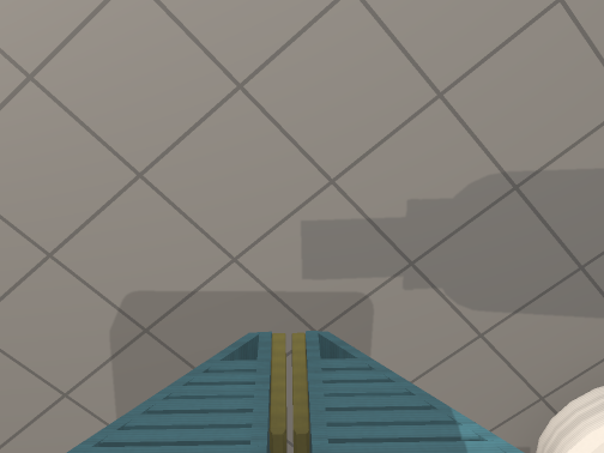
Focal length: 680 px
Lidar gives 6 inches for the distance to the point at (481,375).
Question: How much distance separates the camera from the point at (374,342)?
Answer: approximately 5.7 inches

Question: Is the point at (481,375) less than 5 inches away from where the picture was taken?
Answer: nope

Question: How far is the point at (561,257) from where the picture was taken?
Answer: approximately 5.4 inches

